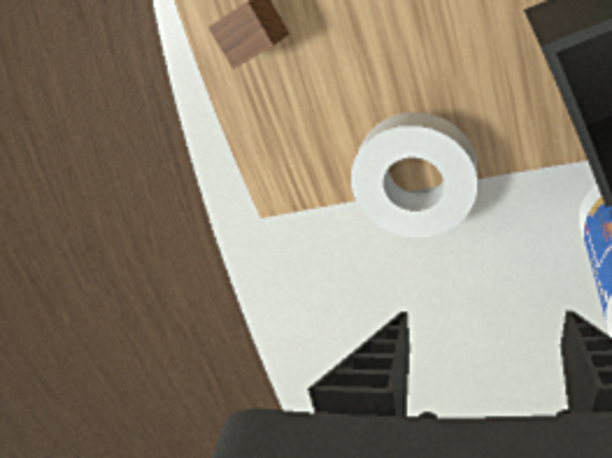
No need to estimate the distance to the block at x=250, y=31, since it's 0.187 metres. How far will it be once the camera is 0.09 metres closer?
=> 0.097 metres
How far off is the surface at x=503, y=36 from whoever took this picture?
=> about 0.179 metres
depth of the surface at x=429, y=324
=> about 0.267 metres
